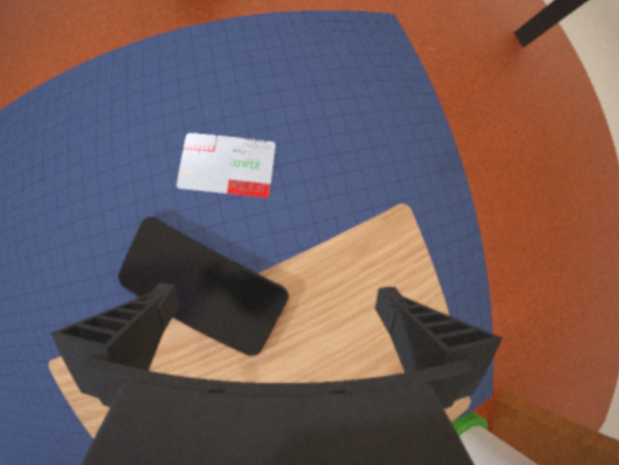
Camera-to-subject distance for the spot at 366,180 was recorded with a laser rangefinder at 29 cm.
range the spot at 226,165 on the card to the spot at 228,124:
4.7 cm
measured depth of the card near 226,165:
26 cm
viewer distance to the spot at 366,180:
29 cm
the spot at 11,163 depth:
19.7 cm
